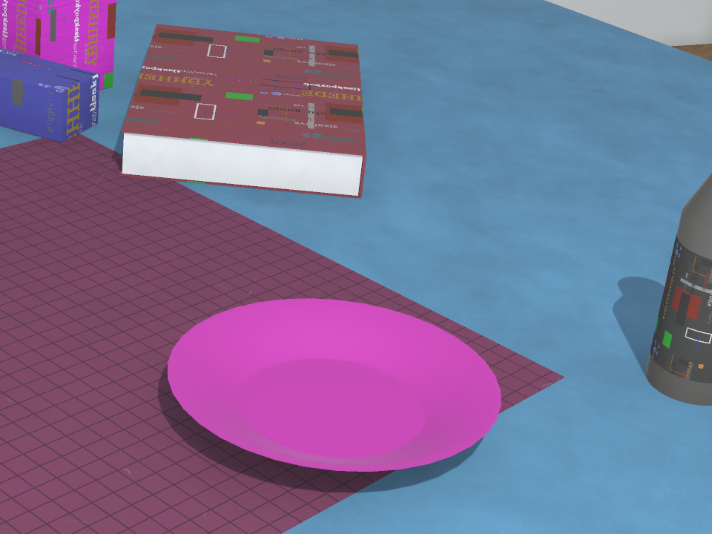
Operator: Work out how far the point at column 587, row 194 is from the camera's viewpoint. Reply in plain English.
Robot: That's 1.122 meters.
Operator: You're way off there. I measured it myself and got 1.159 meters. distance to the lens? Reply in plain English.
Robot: The depth is 1.159 meters.
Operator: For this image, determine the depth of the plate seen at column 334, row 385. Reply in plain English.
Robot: That's 0.85 meters.
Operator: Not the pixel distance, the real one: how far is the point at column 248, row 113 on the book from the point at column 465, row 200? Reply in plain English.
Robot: Straight line: 0.177 meters.
